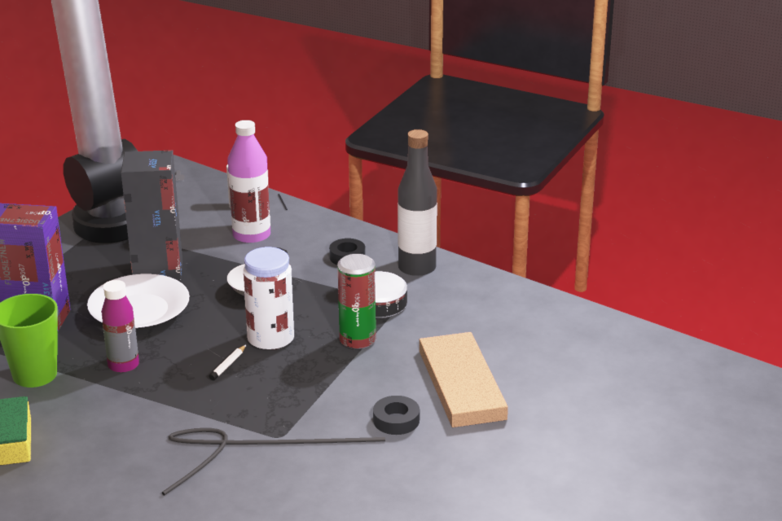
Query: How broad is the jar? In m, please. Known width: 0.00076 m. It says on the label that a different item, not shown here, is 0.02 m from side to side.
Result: 0.00076 m can't be right. It looks like about 0.07 m.
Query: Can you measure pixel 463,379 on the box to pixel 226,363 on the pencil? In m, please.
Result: 0.34 m
